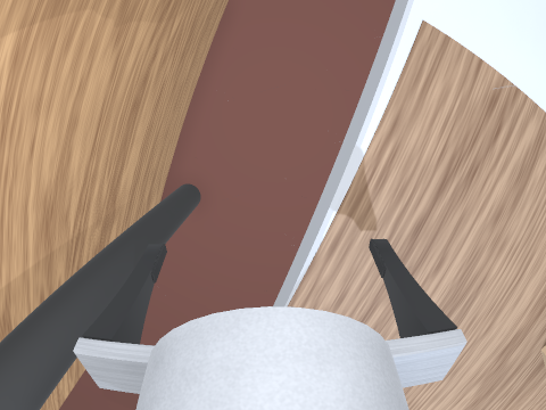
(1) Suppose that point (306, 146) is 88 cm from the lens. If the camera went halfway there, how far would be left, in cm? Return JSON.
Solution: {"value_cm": 44}
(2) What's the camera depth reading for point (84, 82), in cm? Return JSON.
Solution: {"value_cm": 33.6}
